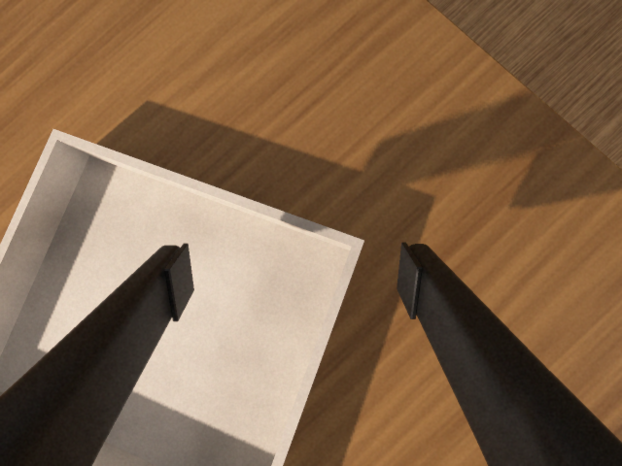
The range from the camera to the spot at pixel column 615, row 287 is 144 millimeters.
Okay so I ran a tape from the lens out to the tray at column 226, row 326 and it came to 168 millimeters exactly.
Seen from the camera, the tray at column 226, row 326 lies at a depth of 168 millimeters.
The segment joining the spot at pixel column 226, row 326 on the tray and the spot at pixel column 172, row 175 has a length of 71 millimeters.
